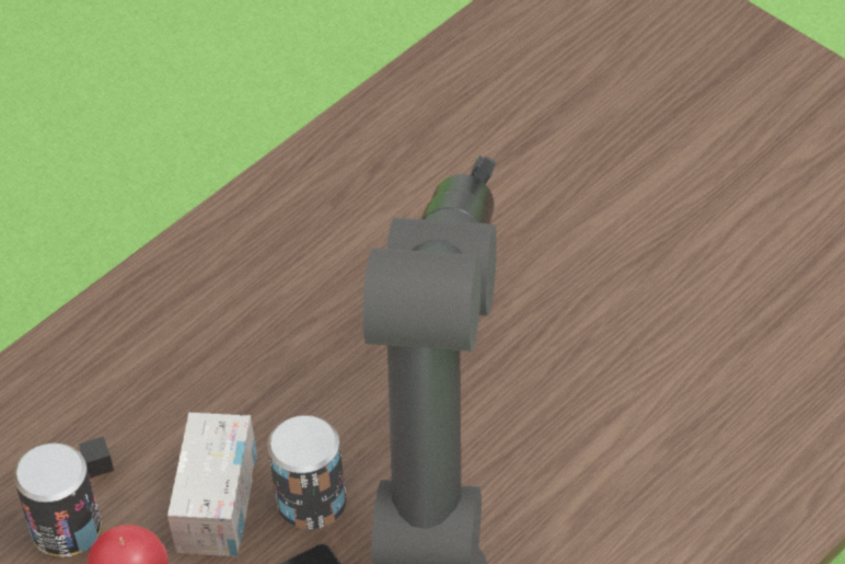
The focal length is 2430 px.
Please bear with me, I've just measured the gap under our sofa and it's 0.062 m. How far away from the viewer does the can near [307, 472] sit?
Approximately 2.49 m.
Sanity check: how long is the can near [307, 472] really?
Somewhere around 0.12 m.
